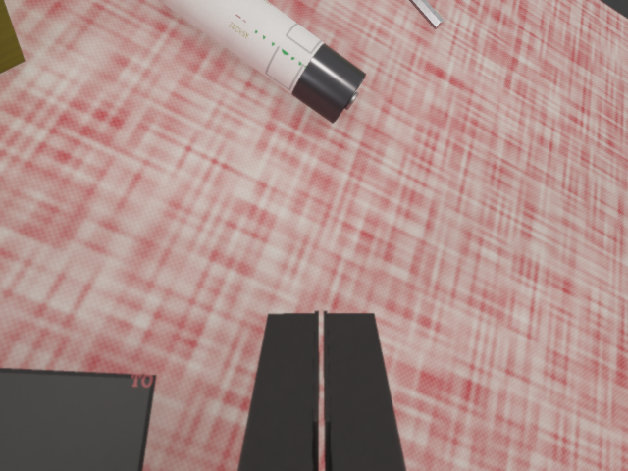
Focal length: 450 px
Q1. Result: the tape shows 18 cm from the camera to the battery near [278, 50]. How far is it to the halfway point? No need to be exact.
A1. 9 cm

